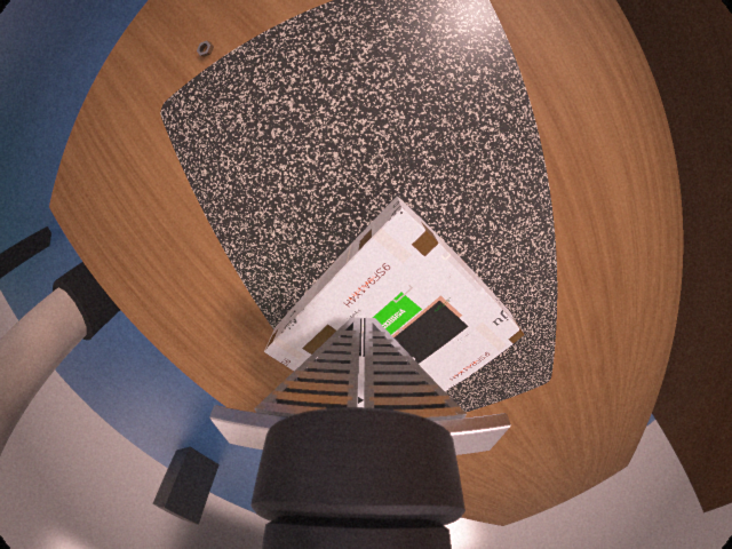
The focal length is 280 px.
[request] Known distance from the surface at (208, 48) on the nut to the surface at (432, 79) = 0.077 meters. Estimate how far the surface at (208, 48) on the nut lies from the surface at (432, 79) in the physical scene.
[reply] 0.077 meters
